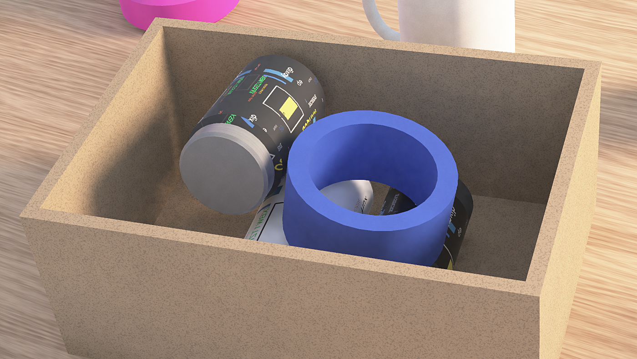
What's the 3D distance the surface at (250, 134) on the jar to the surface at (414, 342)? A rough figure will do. 16 centimetres
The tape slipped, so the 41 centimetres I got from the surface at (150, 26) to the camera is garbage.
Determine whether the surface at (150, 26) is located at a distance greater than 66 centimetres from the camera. Yes
